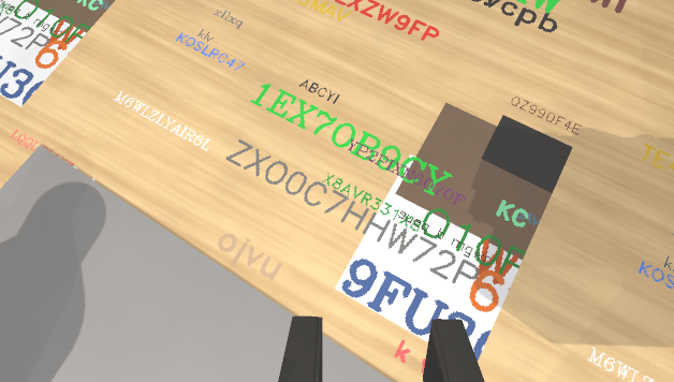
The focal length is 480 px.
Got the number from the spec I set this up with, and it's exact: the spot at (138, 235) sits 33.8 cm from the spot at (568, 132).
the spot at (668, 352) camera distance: 32.5 cm
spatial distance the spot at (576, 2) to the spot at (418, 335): 31.7 cm
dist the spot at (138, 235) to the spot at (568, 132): 33.8 cm
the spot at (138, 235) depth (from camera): 35.4 cm
